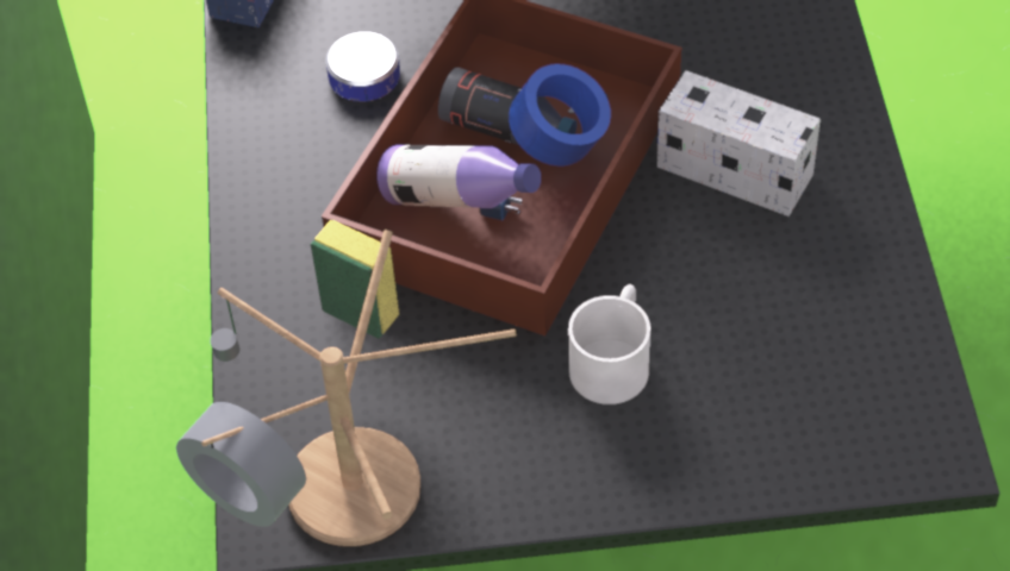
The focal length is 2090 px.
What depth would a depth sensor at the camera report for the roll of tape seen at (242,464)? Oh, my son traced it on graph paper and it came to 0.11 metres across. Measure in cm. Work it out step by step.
Physical span = 11.0 cm (as stated)
Edges: (195, 422), (287, 505)
Span in pixels = sqrt((287 - 195)**2 + (505 - 422)**2) = 124 px
Distance from the camera = focal length * physical span / span in pixels = 2090 * 11.0 / 124 = 185.4 cm
